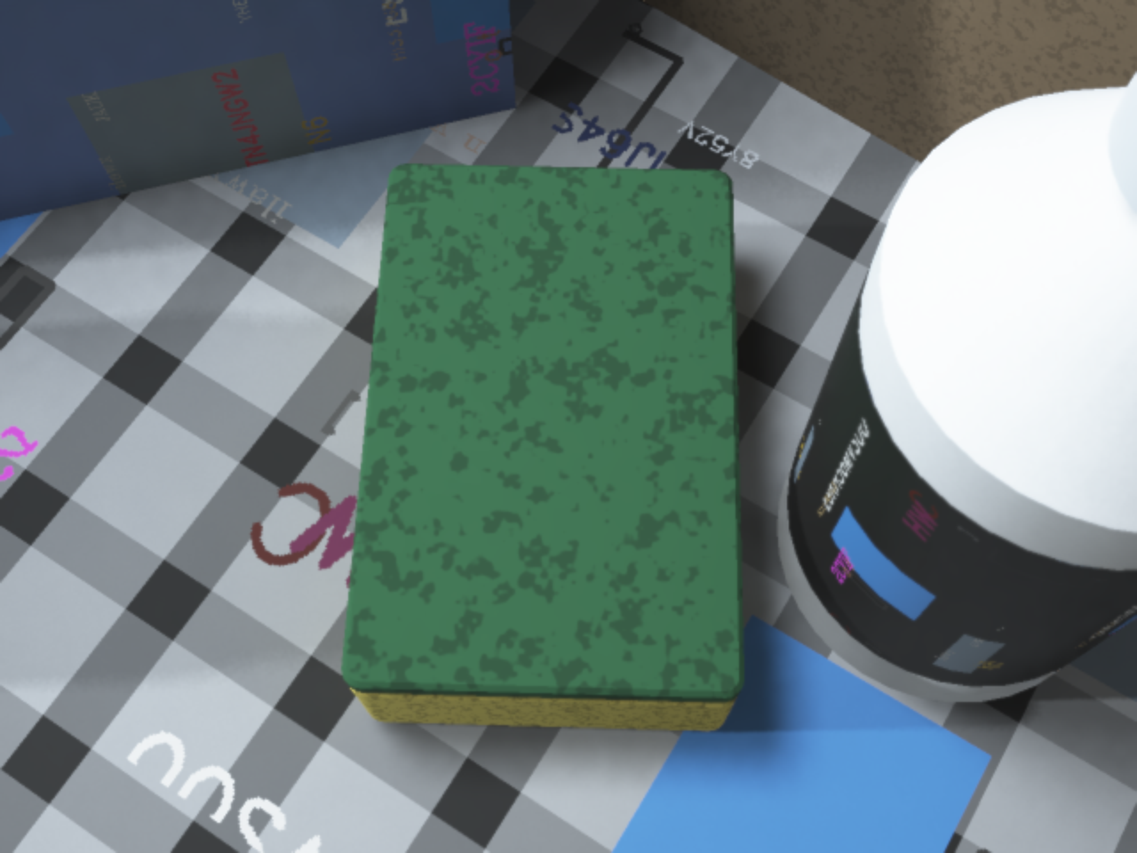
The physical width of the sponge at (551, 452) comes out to 7 cm.
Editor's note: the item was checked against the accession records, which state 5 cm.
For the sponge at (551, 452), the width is 5 cm.
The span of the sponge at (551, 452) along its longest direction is 8 cm.
